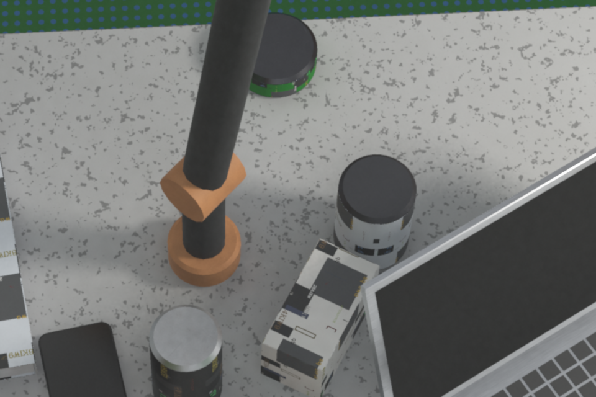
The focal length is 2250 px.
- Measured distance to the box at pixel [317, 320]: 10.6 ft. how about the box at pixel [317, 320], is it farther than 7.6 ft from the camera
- Yes
